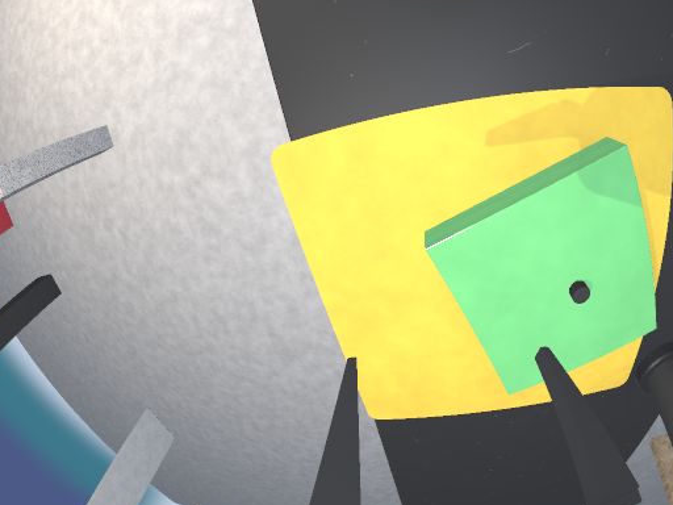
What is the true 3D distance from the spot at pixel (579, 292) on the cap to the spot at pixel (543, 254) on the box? Roughly 5 centimeters.
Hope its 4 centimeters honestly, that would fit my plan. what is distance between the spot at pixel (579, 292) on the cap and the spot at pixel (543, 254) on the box I get 5 centimeters.
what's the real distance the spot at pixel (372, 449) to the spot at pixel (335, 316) It comes to 181 centimeters.
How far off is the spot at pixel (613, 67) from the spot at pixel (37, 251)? My estimate is 270 centimeters.
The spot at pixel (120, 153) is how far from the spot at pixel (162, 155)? My estimate is 24 centimeters.
